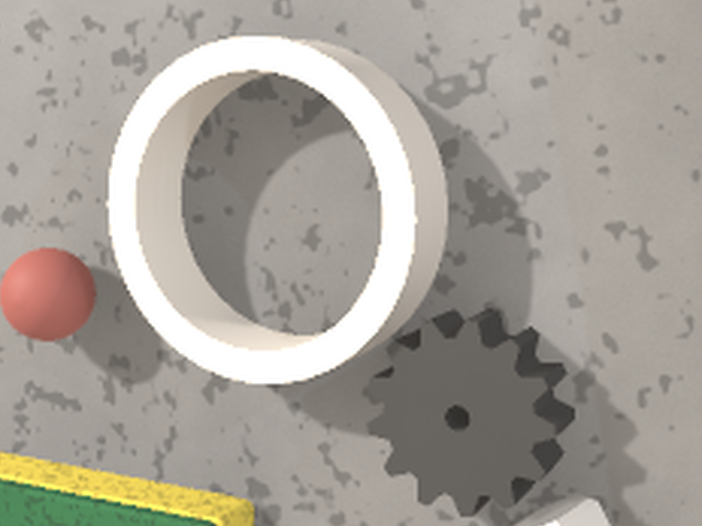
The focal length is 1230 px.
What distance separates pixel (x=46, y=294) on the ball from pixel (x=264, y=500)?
8.8 cm
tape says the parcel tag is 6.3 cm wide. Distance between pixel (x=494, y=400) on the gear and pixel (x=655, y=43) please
9.8 cm
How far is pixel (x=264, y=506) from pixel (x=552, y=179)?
13.2 cm
